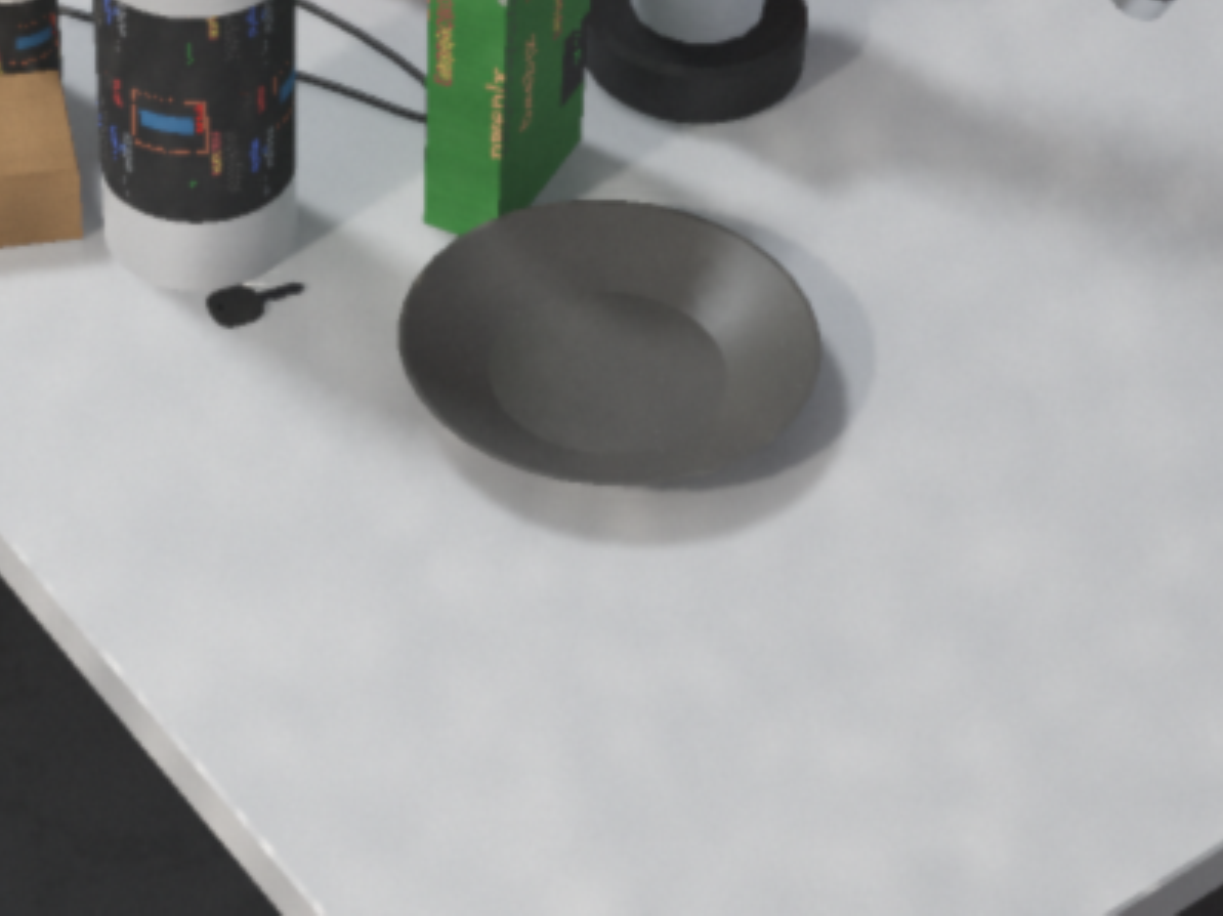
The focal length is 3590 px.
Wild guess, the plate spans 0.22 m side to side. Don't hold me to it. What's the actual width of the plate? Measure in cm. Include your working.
Distance from the camera: about 157.6 cm
Opposite edges: (401, 342), (818, 342)
Apparent span = 818 - 401 = 417 px
Real span = distance from the camera * apparent span / focal length = 157.6 * 417 / 3590 = 18.3 cm
